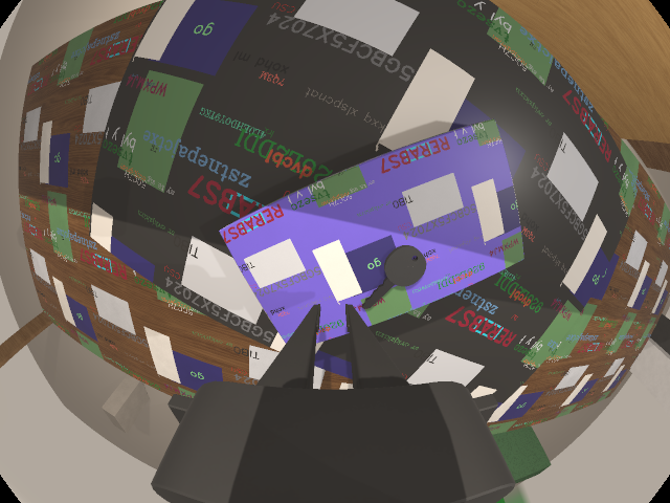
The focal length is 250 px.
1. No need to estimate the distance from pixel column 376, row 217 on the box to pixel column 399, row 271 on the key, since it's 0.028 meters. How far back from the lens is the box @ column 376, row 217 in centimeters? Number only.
11
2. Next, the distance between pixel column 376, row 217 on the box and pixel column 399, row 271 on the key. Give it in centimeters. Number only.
2.8
